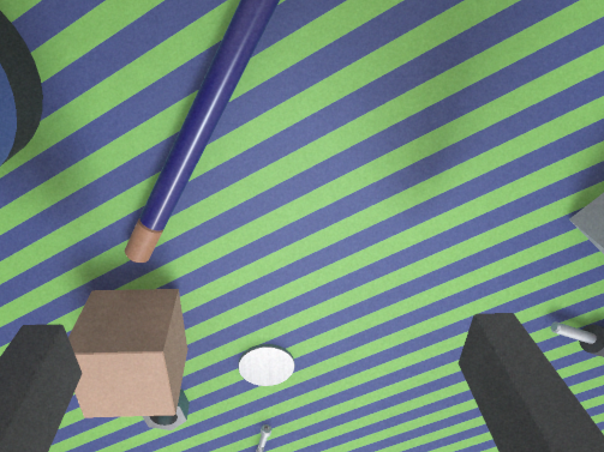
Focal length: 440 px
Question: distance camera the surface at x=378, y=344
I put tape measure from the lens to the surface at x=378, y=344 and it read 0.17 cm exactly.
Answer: Roughly 0.168m. The 0.17 cm figure must have the wrong number or unit.

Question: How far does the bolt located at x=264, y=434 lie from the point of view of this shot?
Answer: I'd estimate 0.184m.

